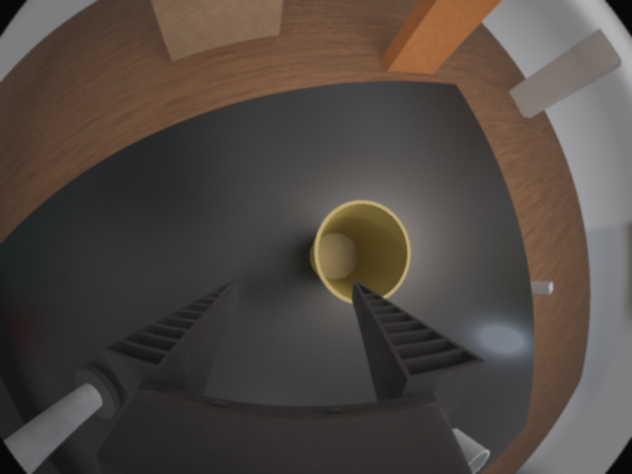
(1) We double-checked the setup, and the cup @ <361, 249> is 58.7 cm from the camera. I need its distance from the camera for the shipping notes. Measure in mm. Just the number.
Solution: 587
